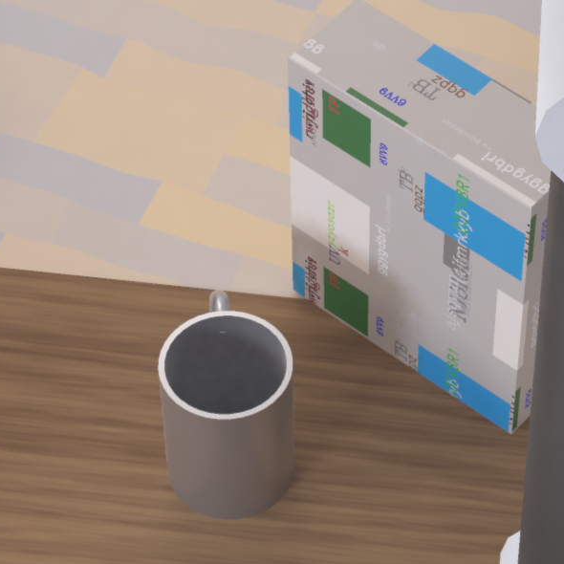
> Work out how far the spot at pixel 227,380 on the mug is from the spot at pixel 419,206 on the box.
Estimated: 0.15 metres.
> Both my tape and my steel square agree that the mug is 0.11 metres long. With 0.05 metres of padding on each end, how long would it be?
It works out to 0.21 metres.
